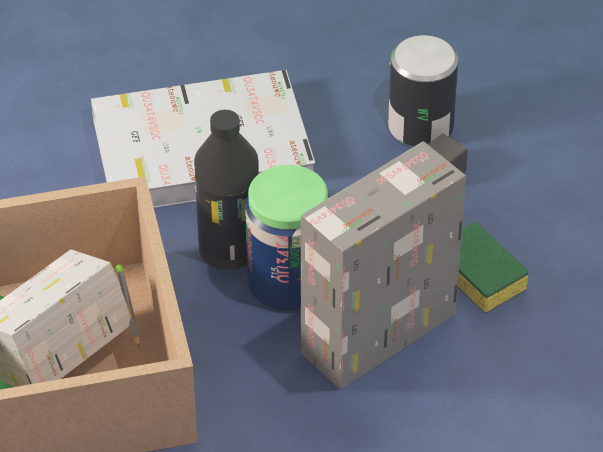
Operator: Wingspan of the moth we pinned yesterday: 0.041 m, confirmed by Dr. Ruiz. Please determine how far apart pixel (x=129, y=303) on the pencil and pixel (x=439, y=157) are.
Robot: Roughly 0.35 m
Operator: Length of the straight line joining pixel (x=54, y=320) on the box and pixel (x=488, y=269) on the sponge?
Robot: Roughly 0.46 m
